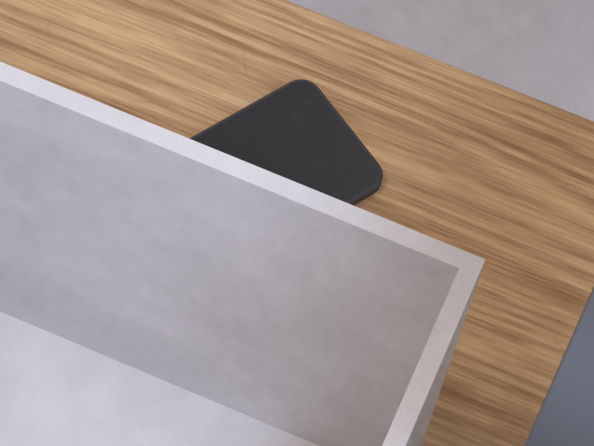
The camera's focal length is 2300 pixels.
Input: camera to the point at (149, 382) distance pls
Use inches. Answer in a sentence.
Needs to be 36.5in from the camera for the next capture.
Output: Seen from the camera, the point at (149, 382) lies at a depth of 42.4in.
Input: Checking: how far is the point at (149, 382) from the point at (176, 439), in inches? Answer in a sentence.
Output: The segment joining the point at (149, 382) and the point at (176, 439) has a length of 1.2in.
